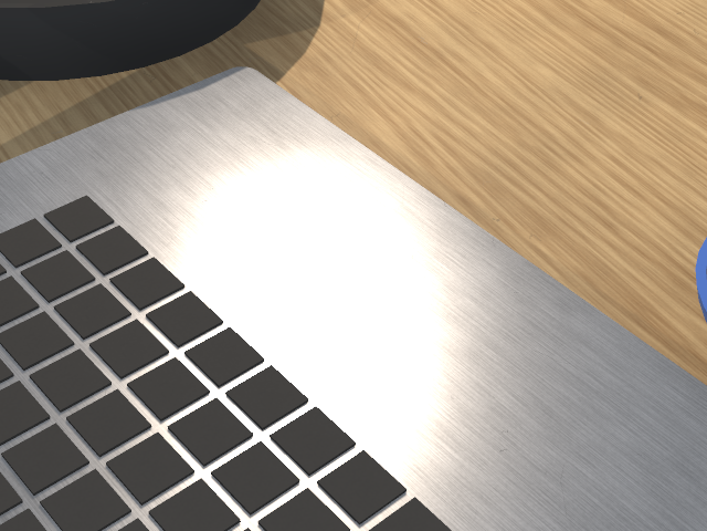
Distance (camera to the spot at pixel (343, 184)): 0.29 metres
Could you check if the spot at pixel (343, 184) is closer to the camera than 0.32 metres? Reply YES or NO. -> YES
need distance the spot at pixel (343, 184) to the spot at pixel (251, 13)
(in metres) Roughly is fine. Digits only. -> 0.1
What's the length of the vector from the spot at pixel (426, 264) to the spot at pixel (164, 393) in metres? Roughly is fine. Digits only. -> 0.07
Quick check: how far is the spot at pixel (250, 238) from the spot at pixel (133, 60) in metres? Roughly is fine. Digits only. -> 0.09
